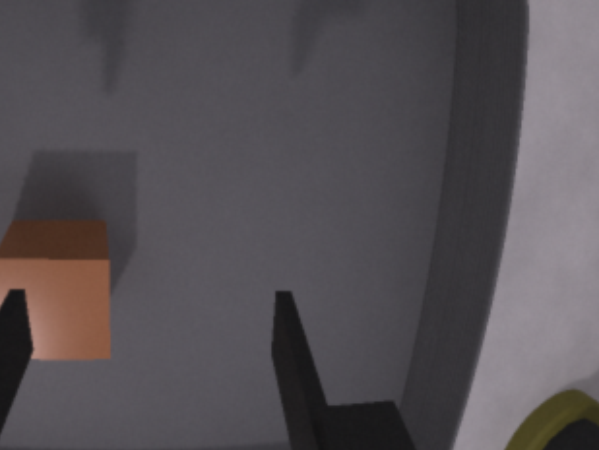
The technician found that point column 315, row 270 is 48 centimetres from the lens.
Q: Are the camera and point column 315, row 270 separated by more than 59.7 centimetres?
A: nope
